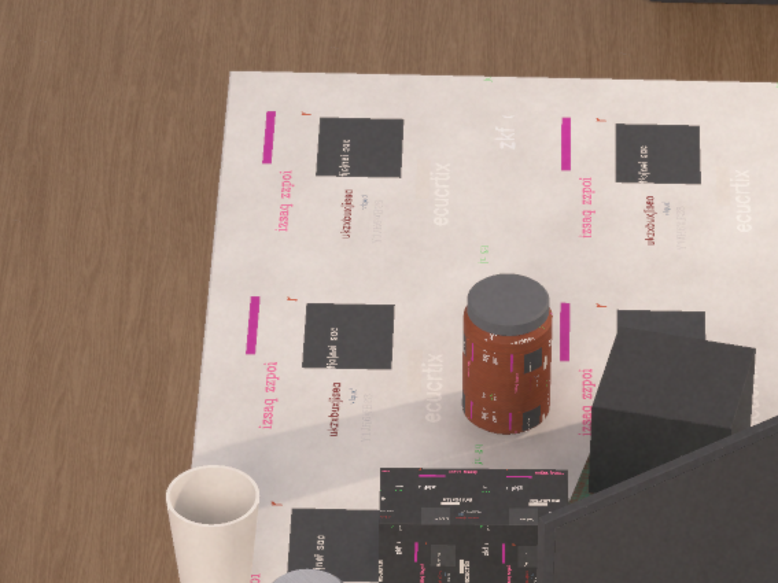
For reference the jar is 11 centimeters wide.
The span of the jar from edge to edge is 11 centimeters.
